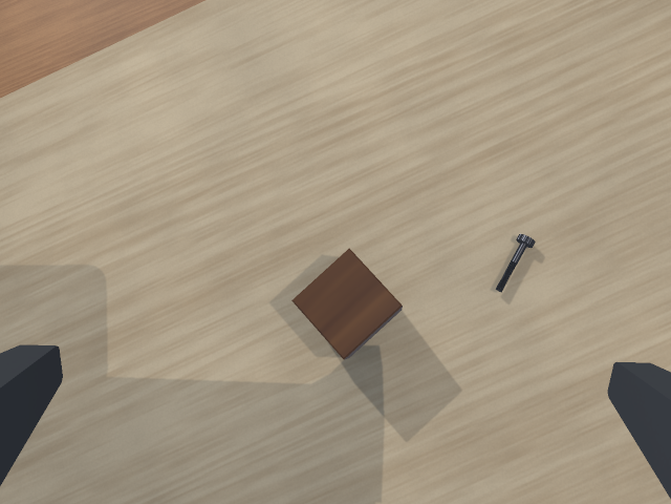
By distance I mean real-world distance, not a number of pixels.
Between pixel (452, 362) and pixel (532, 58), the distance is 13.6 centimeters.
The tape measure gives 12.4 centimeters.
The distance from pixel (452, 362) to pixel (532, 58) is 12.4 centimeters.
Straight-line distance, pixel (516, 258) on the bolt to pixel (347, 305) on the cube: 6.7 centimeters.
